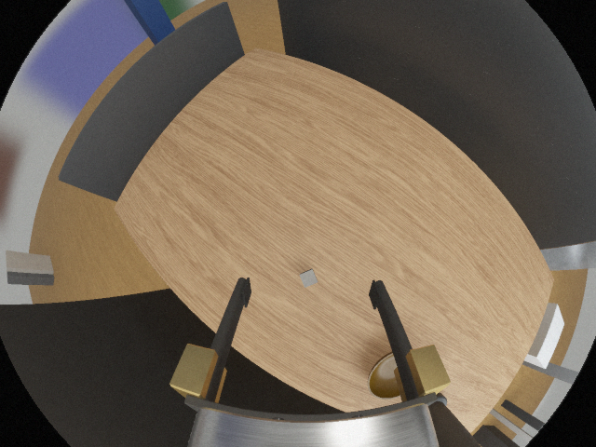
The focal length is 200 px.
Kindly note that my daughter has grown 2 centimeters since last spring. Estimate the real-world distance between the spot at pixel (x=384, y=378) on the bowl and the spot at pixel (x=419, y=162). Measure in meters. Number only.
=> 0.378
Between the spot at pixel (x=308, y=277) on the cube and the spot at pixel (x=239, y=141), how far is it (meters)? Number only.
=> 0.259
